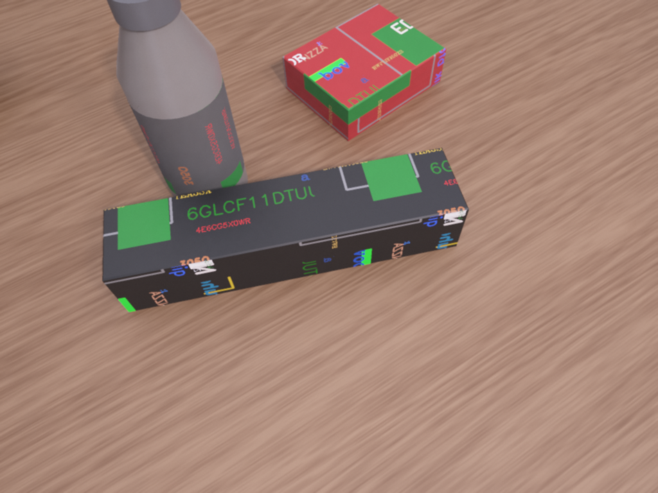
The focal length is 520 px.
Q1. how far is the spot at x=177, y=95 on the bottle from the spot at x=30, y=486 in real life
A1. 198 millimetres

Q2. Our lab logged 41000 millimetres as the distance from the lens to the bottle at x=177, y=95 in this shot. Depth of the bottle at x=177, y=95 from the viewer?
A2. 41000 millimetres can't be right. It looks like about 247 millimetres.

